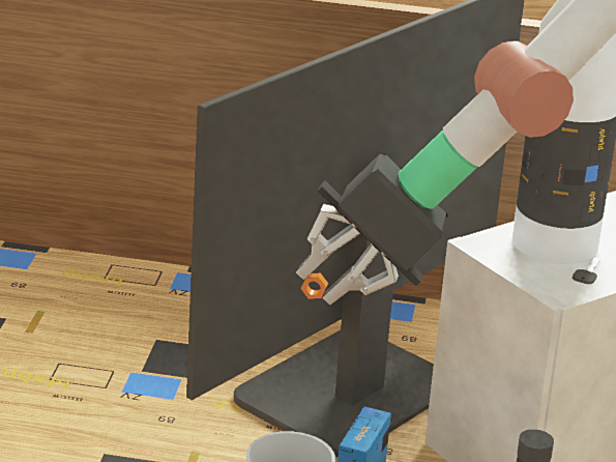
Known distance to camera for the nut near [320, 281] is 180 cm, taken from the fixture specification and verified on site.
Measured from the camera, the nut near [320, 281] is 180 cm away.
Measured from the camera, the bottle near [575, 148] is 203 cm away.
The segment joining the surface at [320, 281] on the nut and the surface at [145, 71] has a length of 86 cm.
